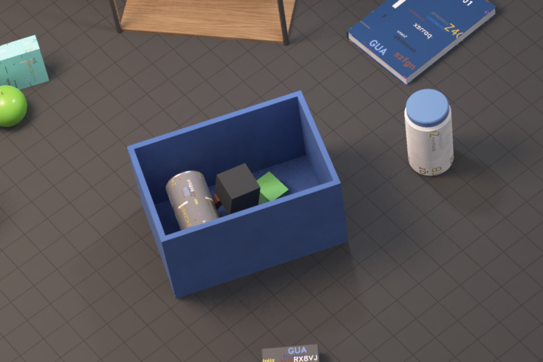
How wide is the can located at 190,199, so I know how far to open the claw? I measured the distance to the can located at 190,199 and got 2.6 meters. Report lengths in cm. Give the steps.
Depth = 260.0 cm (given)
Opposite edges: (172, 205), (209, 191)
Size in the image = sqrt((209 - 172)^2 + (205 - 191)^2) = 40 px
Focal length: about 2180 px
Real size = depth * size in the image / focal length = 260.0 * 40 / 2180 = 4.8 cm
